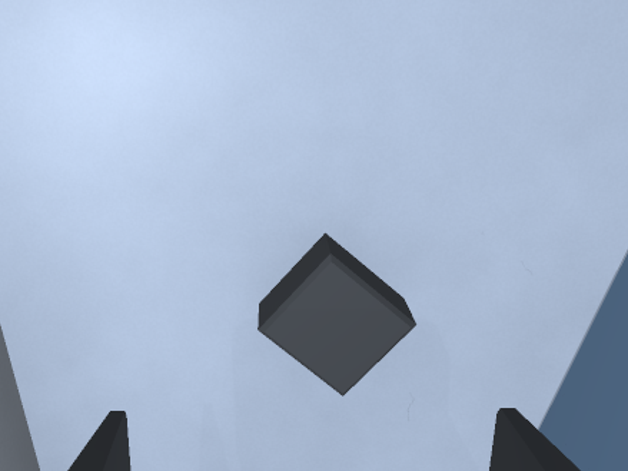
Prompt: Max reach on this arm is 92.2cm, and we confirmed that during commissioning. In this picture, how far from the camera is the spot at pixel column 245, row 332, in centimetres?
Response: 18.3cm

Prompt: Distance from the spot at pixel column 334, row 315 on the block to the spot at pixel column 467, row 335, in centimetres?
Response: 4.9cm

